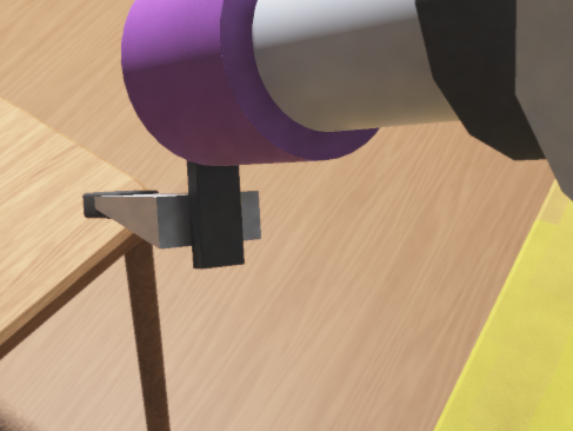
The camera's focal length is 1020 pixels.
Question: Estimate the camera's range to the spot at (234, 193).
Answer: 312 millimetres

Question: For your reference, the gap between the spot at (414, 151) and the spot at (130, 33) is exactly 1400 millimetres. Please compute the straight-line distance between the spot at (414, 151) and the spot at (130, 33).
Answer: 1400 millimetres

